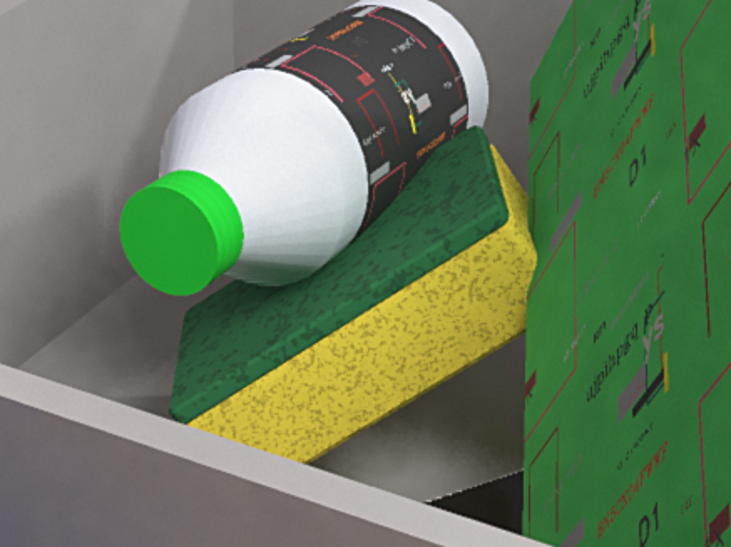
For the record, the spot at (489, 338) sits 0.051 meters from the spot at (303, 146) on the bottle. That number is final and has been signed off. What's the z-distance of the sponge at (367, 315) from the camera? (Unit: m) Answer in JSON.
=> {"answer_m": 0.34}
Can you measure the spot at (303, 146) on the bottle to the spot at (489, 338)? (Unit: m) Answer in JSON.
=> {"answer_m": 0.051}
